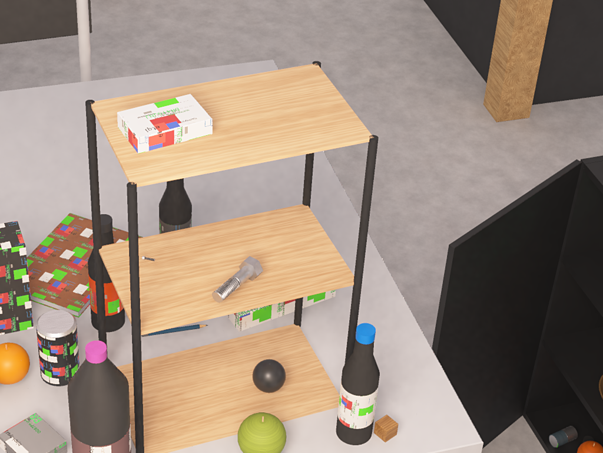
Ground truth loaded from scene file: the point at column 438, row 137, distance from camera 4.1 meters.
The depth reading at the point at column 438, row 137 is 4.1 meters.
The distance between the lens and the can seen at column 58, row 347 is 2.13 meters.
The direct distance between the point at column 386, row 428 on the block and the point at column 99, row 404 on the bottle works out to 0.51 meters.
